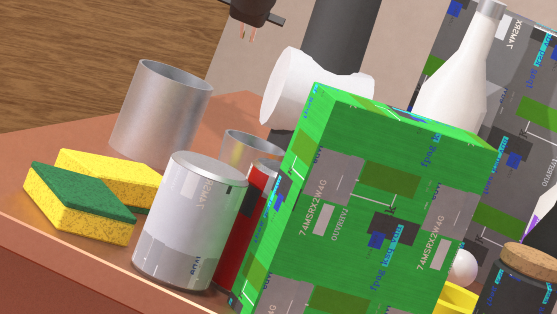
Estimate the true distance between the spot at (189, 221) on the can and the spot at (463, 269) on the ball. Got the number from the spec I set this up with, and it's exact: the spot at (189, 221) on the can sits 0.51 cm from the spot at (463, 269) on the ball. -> That 0.51 cm doesn't fit this picture. I'd estimate 0.51 meters.
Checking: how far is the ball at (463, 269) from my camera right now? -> approximately 2.38 meters
